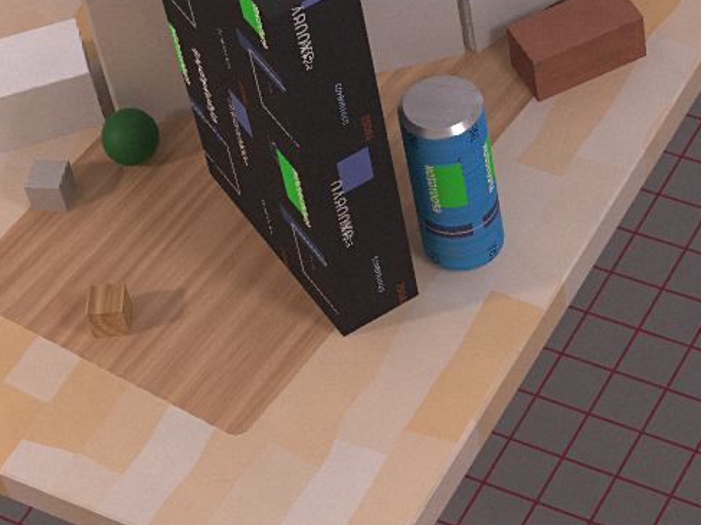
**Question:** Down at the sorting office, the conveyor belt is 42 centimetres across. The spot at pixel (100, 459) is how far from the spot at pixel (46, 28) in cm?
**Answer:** 34 centimetres

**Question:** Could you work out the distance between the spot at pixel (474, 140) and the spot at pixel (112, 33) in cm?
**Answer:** 29 centimetres

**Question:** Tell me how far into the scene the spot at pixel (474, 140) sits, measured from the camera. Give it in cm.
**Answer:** 161 centimetres

